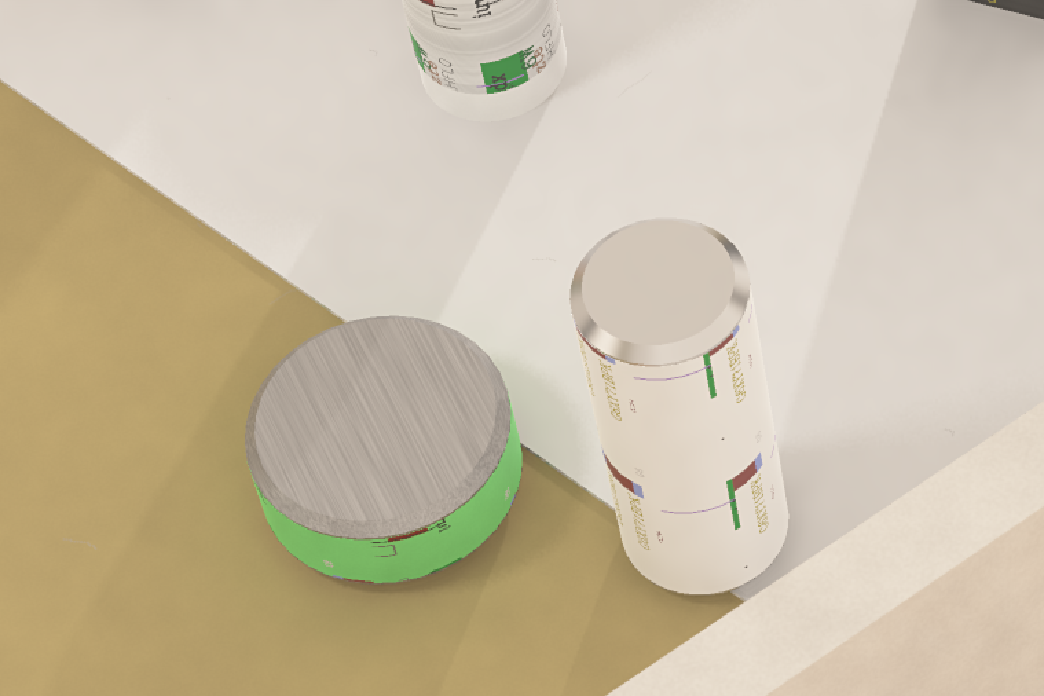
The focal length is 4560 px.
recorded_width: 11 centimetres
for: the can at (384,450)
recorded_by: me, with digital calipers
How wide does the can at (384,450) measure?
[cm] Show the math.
Actual span ≈ 11.0 cm, as given
Answer: 11.0 cm
